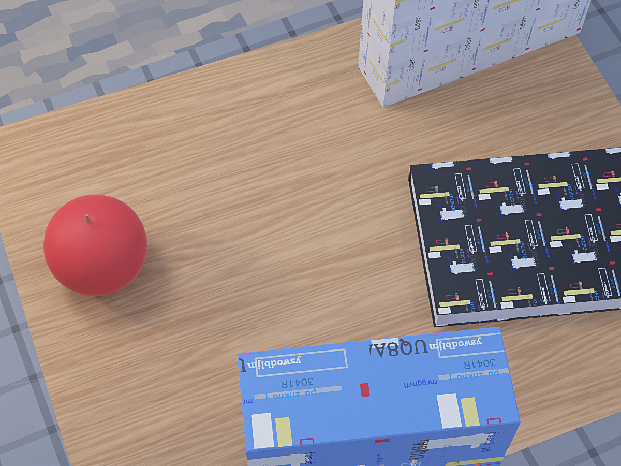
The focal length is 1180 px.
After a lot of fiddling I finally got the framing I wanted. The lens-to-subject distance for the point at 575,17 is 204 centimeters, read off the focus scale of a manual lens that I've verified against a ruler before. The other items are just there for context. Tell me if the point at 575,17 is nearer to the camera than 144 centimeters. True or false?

false

